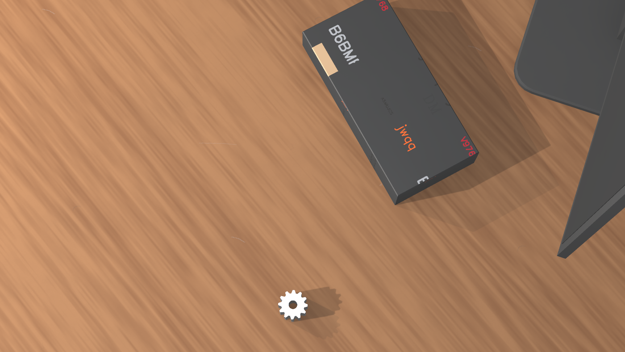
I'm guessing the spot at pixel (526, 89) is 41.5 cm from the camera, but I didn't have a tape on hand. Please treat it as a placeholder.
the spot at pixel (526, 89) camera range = 123.2 cm
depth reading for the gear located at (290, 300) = 116.6 cm
